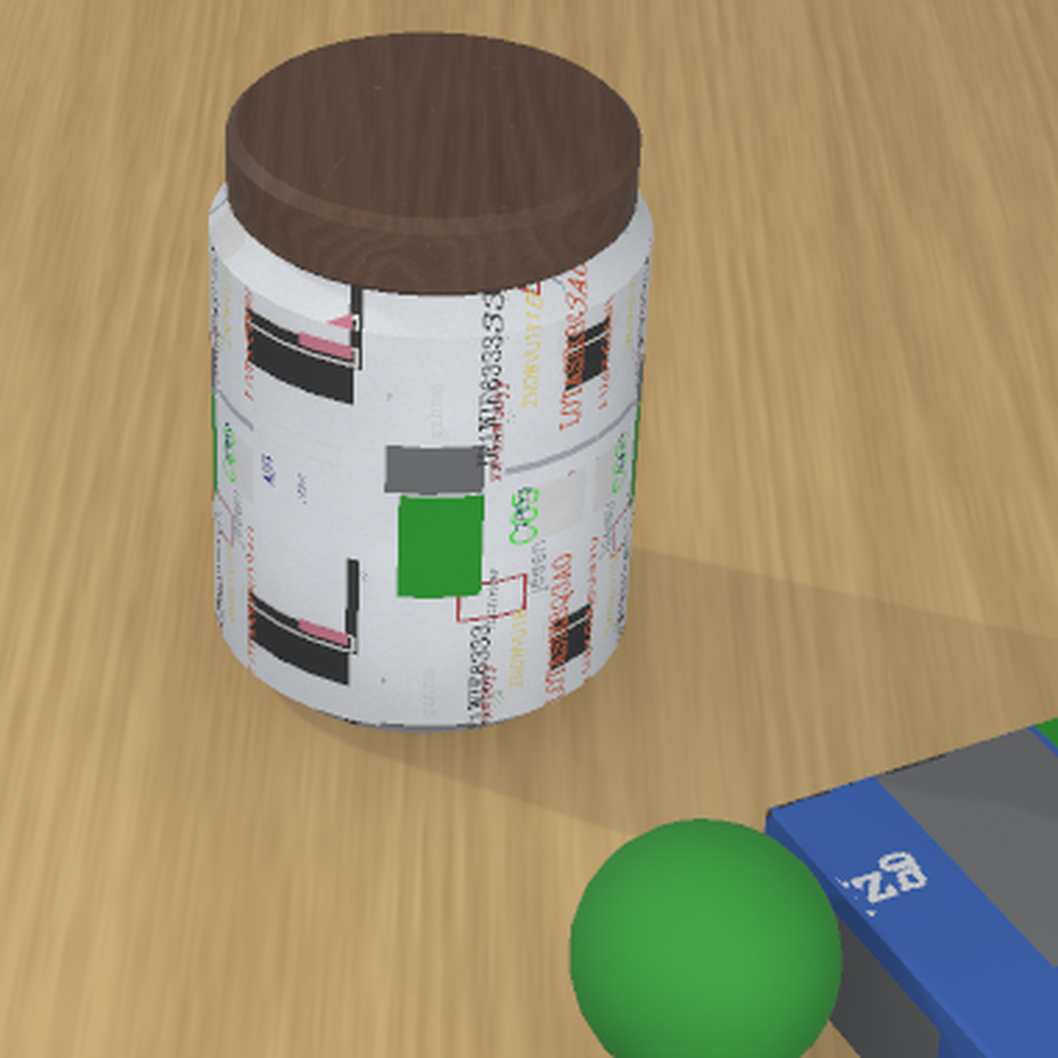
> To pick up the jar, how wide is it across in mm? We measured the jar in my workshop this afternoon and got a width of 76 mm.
76 mm
